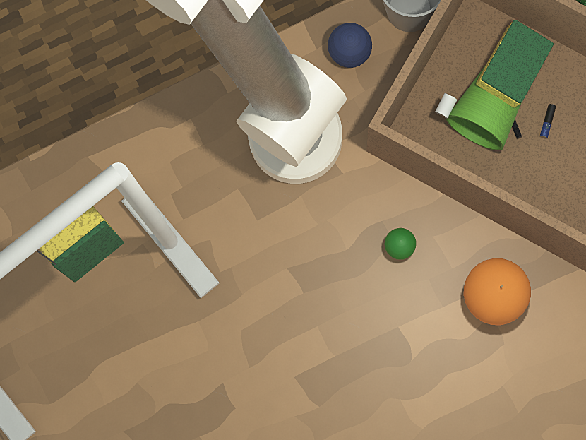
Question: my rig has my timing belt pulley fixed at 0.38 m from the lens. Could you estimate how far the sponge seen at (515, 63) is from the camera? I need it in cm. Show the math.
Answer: Real span ≈ 9.3 cm
Opposite edges: (496, 96), (533, 31)
Span in the image = √((533 - 496)² + (96 - 31)²) = 75 px
Focal length ≈ 1290 px
Depth = focal length · real span / span in the image = 1290 · 9.3 / 75 = 160.0 cm
